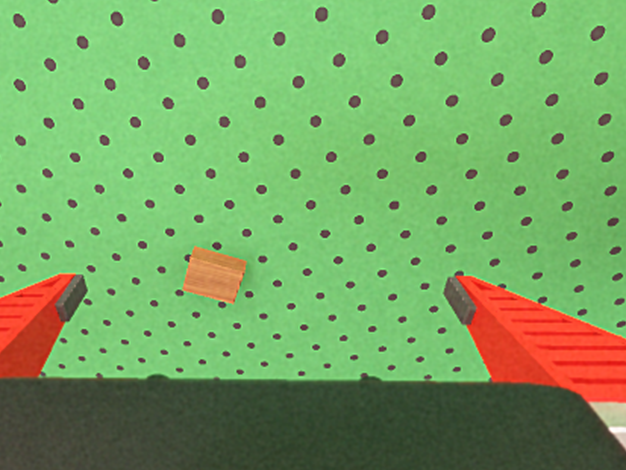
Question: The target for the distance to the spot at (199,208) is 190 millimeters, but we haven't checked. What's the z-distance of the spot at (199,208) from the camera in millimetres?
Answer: 197 millimeters

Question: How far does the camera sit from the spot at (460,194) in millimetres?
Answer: 204 millimeters

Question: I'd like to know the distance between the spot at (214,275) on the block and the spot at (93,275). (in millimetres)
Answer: 75 millimeters

